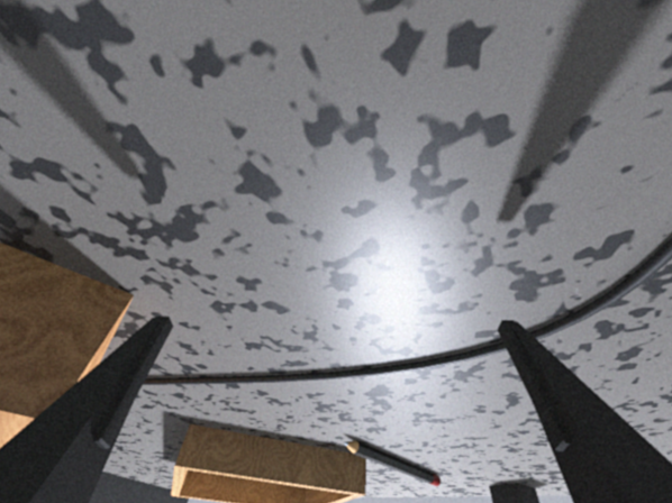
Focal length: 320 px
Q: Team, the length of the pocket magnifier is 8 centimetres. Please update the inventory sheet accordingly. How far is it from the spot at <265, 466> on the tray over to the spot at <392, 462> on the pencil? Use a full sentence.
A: The vector from the spot at <265, 466> on the tray to the spot at <392, 462> on the pencil has a length of 10.3 centimetres.
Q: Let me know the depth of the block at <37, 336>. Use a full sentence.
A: The block at <37, 336> is at a depth of 10.9 centimetres.
